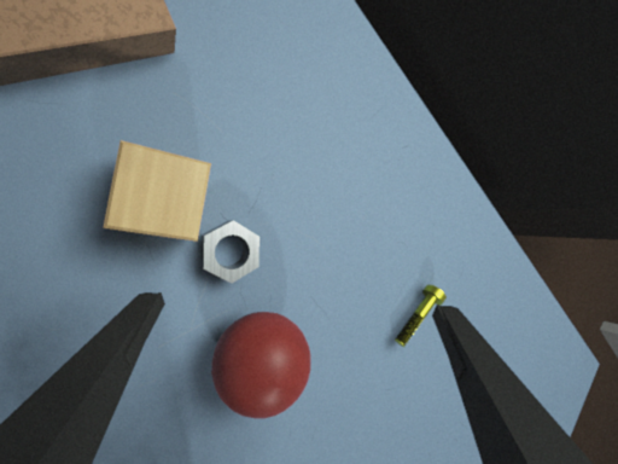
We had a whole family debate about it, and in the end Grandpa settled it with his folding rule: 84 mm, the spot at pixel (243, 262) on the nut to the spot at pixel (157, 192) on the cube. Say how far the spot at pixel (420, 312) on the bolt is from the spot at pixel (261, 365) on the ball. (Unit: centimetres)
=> Around 19.8 centimetres.
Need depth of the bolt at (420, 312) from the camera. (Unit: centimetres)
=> Around 32.3 centimetres.
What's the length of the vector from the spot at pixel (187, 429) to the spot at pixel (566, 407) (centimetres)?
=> Around 58.7 centimetres.
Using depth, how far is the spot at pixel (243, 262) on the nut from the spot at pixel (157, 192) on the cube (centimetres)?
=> 8.4 centimetres.
